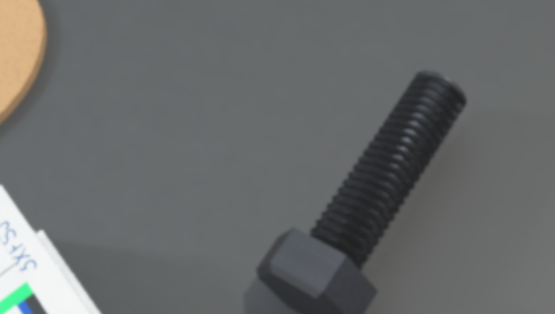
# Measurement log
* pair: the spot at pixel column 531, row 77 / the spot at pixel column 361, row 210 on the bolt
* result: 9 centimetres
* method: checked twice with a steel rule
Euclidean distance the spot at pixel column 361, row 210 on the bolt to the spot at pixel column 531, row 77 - 9 centimetres
